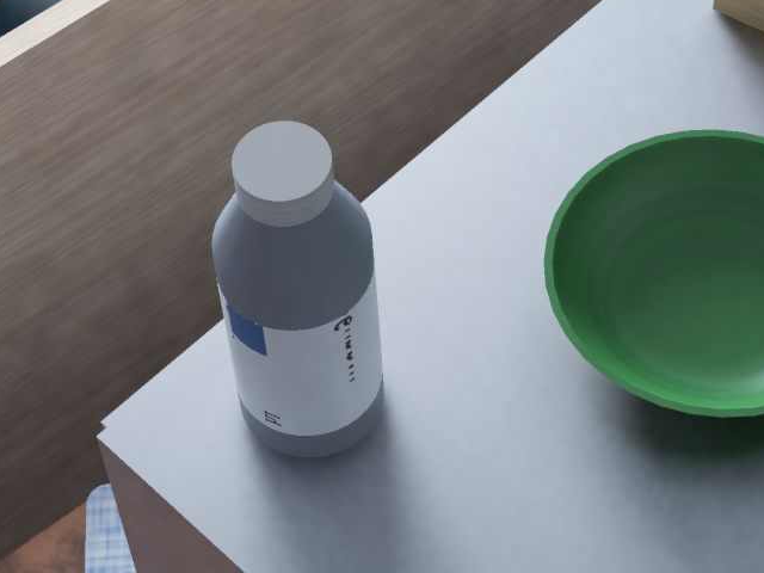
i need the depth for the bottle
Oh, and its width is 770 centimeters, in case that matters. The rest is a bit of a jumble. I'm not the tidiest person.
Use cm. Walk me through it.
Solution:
770 centimeters can't be right, so I'll go by the picture.
True span ≈ 4.9 cm
Edges: (220, 297), (375, 280)
Apparent span = √((375 − 220)² + (297 − 280)²) = 156 px
Focal length ≈ 2200 px
Depth = focal length × true span ÷ apparent span = 2200 × 4.9 ÷ 156 = 69.1 cm
